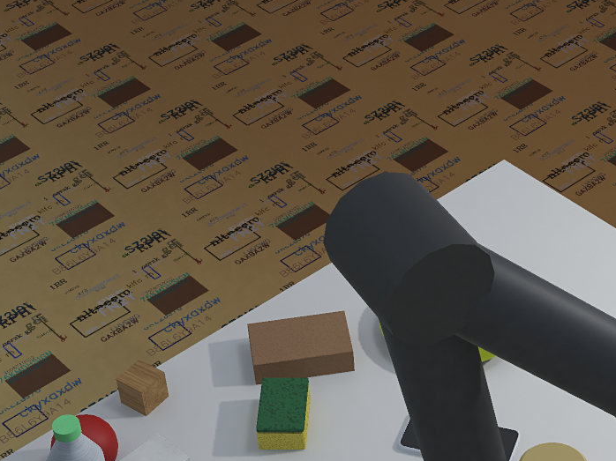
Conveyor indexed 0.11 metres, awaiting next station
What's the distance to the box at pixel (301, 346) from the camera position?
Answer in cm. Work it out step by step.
Real size ≈ 12.8 cm
Edge pixels: (252, 354), (351, 340)
Size in pixels = √((351 - 252)² + (354 - 340)²) = 100 px
Focal length ≈ 1620 px
Depth = focal length × real size / size in pixels = 1620 × 12.8 / 100 = 207.4 cm
